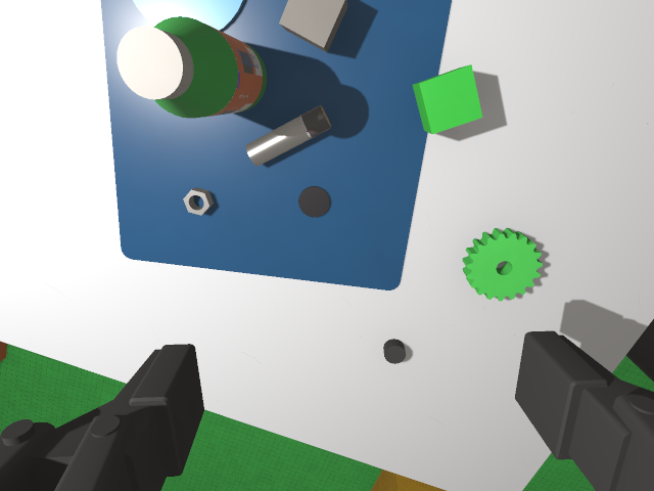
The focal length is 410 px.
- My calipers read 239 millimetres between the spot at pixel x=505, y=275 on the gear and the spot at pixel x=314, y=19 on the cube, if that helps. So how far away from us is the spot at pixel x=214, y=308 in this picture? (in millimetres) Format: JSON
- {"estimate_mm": 377}
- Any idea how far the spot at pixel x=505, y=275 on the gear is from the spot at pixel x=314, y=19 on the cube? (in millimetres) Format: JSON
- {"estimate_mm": 239}
